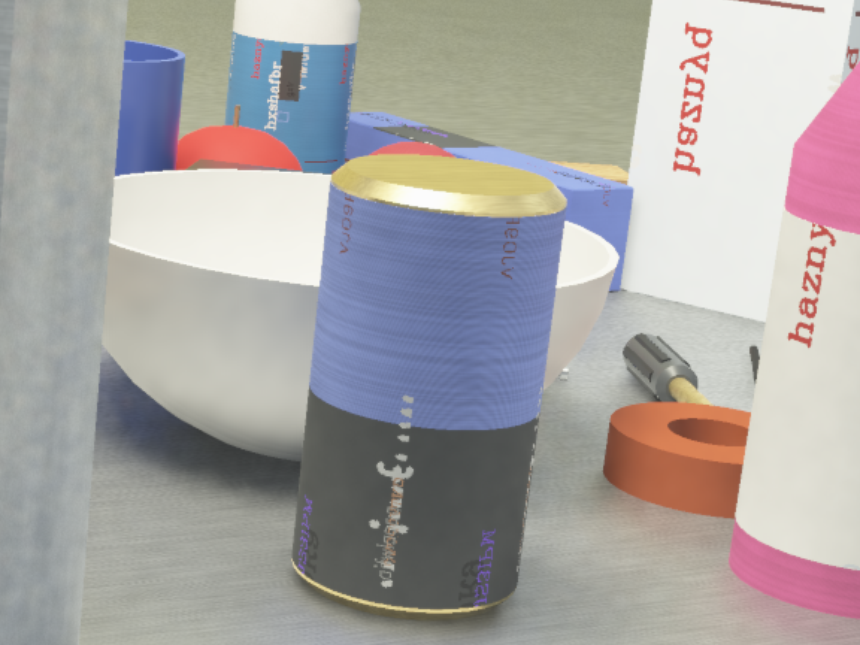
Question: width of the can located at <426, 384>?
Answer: Around 6.4 centimetres across.

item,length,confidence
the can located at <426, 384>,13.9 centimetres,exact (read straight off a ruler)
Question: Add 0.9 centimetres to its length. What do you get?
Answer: That would be 14.8 centimetres.

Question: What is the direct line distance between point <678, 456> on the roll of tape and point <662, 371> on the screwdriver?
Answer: Straight line: 13.6 centimetres.

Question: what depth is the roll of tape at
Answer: 78.1 centimetres.

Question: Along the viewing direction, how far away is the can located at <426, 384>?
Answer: The camera is 63.8 centimetres from the can located at <426, 384>.

